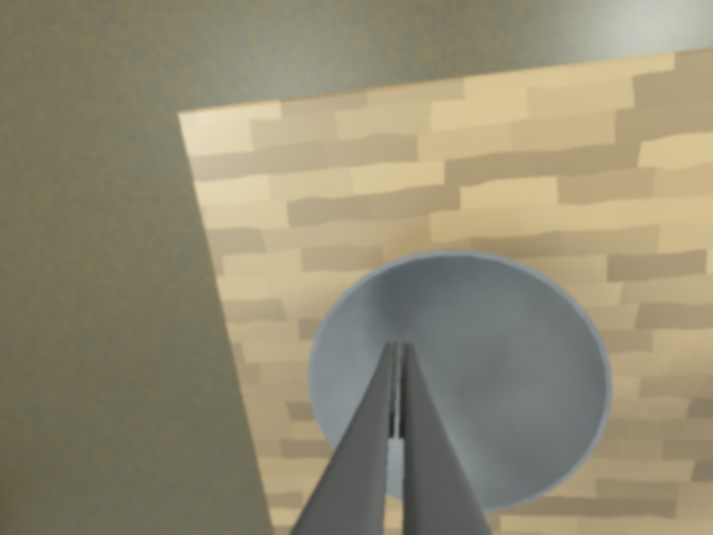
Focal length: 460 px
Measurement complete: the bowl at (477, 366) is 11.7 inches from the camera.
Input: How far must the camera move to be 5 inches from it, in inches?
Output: 6.7 inches
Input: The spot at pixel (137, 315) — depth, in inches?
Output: 55.2 inches
